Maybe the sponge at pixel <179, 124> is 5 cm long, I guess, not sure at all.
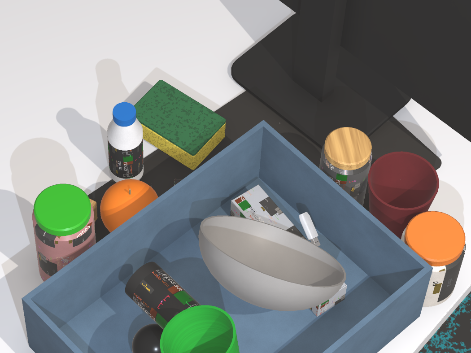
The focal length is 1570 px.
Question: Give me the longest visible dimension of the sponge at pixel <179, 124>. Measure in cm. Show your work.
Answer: Distance: about 214.1 cm
Edges: (139, 100), (214, 147)
Size in the image = sqrt((214 - 139)^2 + (147 - 100)^2) = 89 px
Real size = distance * size in the image / focal length = 214.1 * 89 / 1570 = 12.1 cm
